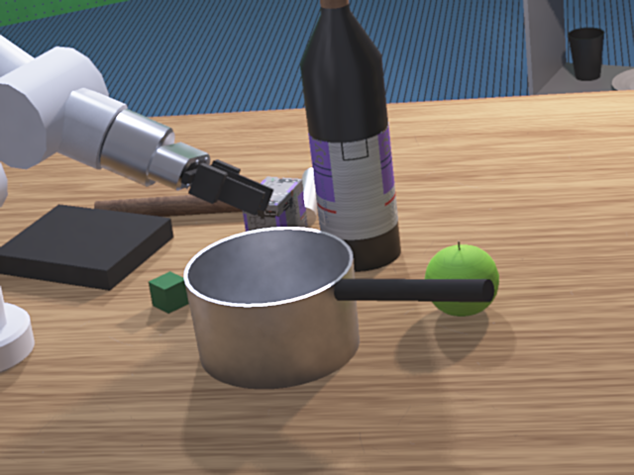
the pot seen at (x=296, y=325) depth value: 5 feet
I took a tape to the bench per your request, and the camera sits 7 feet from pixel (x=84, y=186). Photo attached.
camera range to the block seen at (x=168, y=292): 6 feet
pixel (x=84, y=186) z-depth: 7 feet
